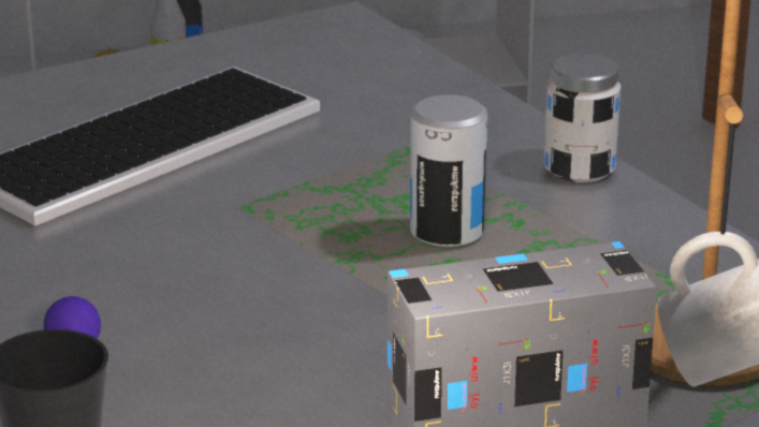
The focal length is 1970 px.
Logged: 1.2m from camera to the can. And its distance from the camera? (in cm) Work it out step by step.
Distance from the camera ~ 120.0 cm (your figure)
There's nothing to calculate: the depth is 120.0 cm.
